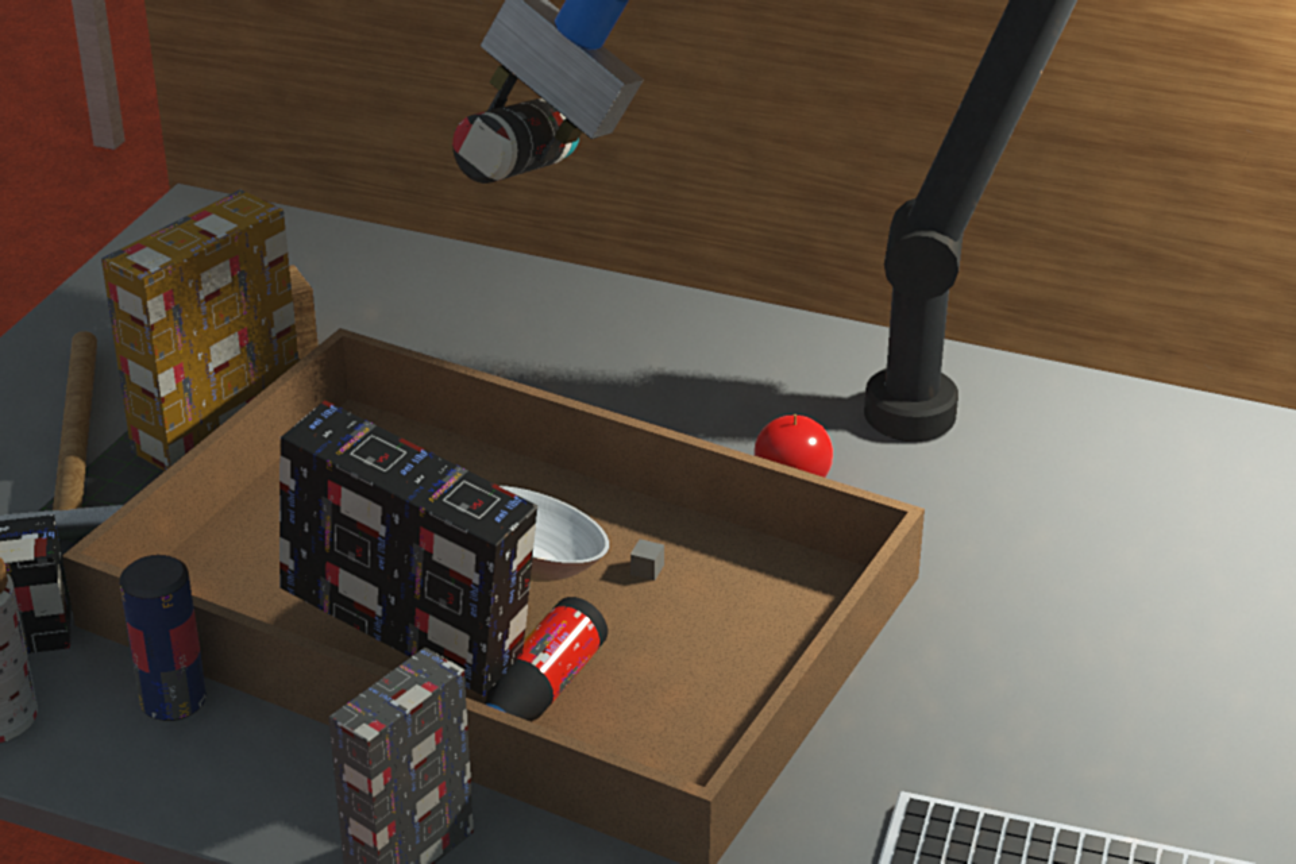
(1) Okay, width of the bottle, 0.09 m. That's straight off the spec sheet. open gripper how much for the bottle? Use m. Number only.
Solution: 0.09
